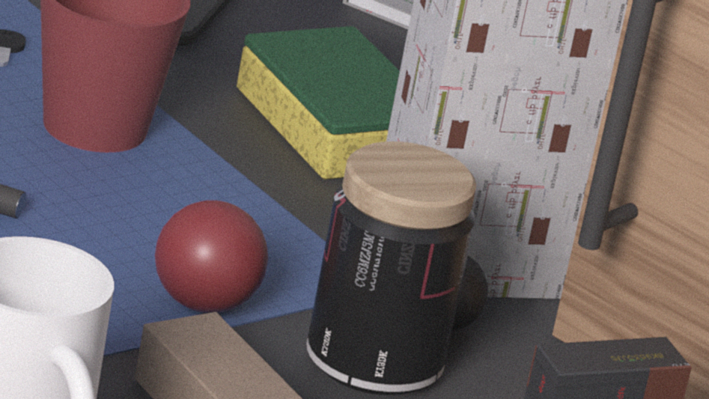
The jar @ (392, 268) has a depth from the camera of 174cm.
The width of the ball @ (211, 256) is 5cm.
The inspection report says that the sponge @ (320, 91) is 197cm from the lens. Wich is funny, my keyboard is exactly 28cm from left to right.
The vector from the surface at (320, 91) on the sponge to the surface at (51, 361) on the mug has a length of 41cm.
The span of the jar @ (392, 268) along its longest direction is 12cm.
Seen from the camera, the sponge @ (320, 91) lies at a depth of 197cm.
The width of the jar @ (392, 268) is 7cm.
